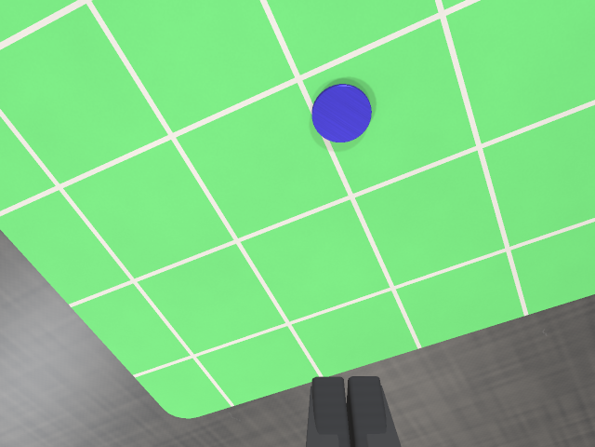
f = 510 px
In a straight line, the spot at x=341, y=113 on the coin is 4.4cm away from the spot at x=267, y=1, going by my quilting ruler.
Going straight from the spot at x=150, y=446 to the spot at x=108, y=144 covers 18.2cm.
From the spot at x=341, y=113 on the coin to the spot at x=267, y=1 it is 4.4cm.
